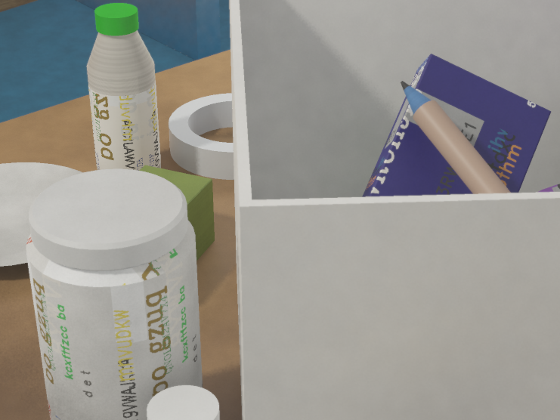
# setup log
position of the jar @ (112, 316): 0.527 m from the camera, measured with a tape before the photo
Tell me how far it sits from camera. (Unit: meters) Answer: That's given as 0.527 m.
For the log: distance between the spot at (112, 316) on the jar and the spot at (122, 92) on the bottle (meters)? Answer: Straight line: 0.32 m.
